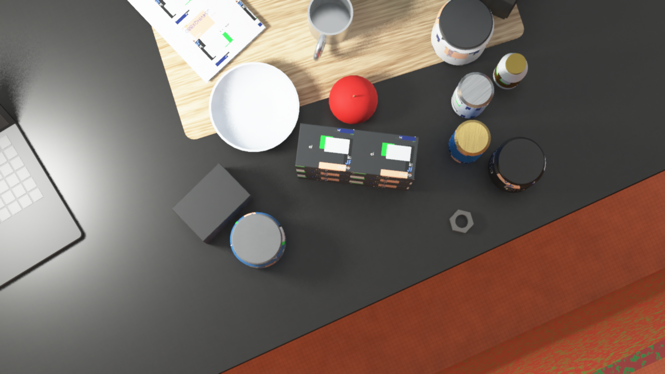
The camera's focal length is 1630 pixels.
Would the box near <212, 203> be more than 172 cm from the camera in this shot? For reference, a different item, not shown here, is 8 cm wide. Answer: Yes.
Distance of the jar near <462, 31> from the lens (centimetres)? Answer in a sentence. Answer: I'd say 238 cm.
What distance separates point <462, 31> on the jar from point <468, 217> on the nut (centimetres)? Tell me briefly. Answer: ~29 cm
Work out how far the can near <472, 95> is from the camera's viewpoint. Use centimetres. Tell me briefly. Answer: Roughly 238 cm.
